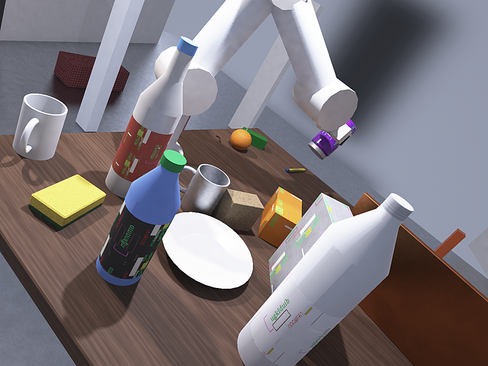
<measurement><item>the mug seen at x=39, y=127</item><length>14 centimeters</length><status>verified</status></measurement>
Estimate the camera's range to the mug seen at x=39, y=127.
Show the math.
Actual size = 14.0 cm (your figure)
Opposite edges: (32, 159), (47, 95)
Apparent size = √((47 - 32)² + (159 - 95)²) = 66 px
Focal length ≈ 350 px
Depth = focal length × actual size / apparent size = 350 × 14.0 / 66 = 74.2 cm
